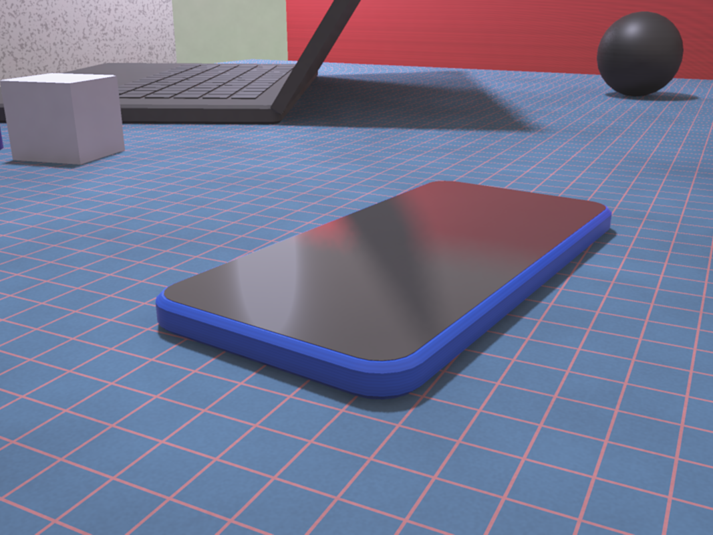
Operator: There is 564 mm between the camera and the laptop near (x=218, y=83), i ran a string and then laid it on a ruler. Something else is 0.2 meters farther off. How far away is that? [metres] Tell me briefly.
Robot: Going by the figure you gave, it's 0.764 meters.
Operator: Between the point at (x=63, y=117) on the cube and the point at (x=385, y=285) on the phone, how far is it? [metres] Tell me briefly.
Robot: I get 0.23 meters.
